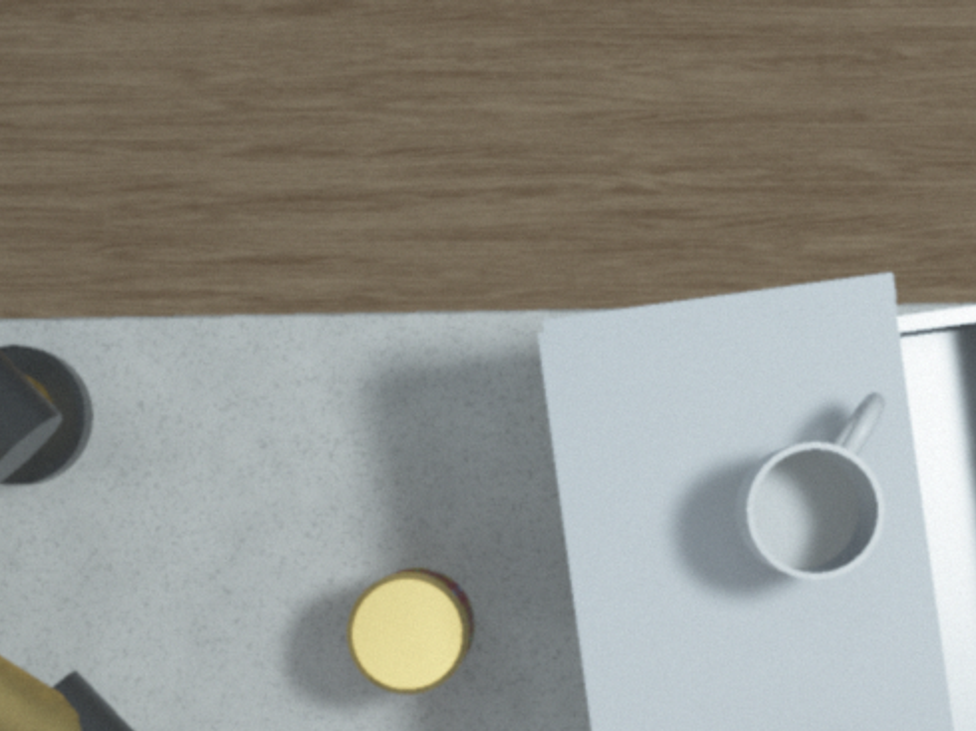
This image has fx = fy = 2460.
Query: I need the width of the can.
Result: 0.08 m.
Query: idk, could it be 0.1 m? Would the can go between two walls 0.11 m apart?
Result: Yes.
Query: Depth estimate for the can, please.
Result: 1.48 m.
